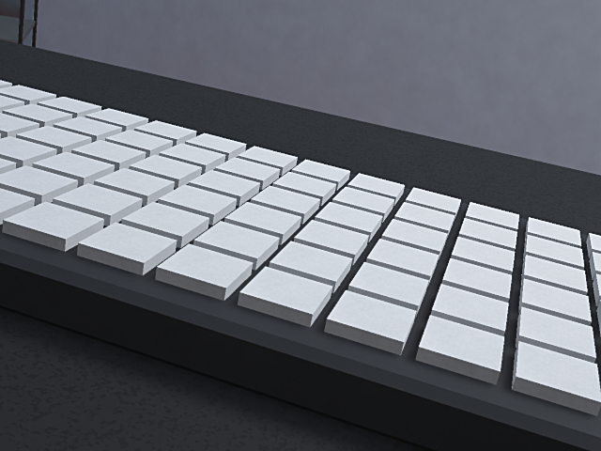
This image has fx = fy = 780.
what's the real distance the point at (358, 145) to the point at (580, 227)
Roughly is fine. Approximately 11 cm.
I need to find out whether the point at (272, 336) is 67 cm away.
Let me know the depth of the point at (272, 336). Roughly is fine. Approximately 15 cm.
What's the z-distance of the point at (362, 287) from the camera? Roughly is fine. Approximately 17 cm.
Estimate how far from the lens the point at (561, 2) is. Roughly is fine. Approximately 213 cm.
